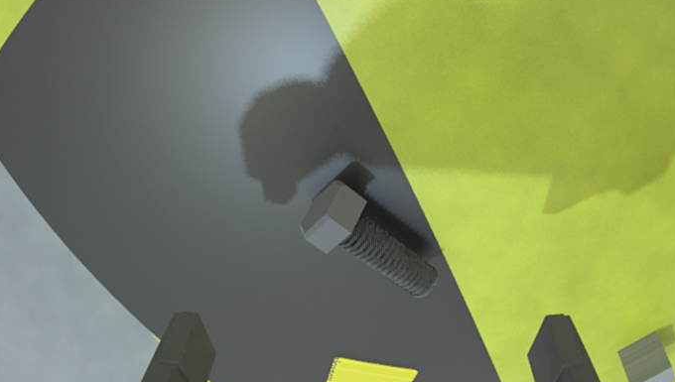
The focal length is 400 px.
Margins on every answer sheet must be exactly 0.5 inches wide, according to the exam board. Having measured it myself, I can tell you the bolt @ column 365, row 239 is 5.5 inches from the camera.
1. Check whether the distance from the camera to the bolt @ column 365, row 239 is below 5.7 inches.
Yes
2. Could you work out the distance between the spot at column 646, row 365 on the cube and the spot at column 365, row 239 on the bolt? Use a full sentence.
The straight-line distance between the spot at column 646, row 365 on the cube and the spot at column 365, row 239 on the bolt is 7.7 inches.
